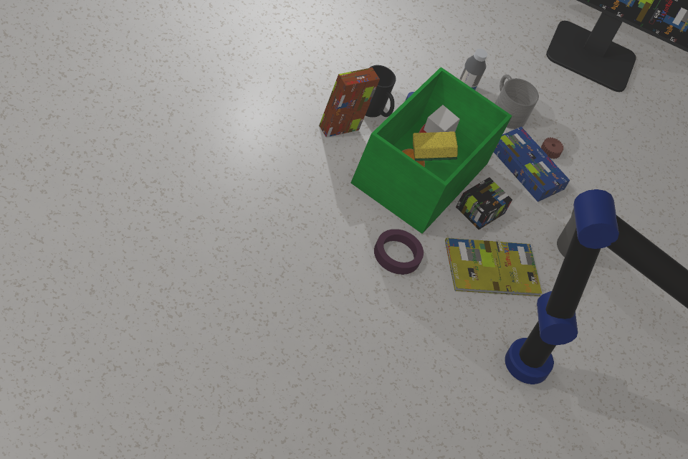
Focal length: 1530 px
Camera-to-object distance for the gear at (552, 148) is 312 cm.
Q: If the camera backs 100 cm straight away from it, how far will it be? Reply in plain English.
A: It works out to 412 cm.
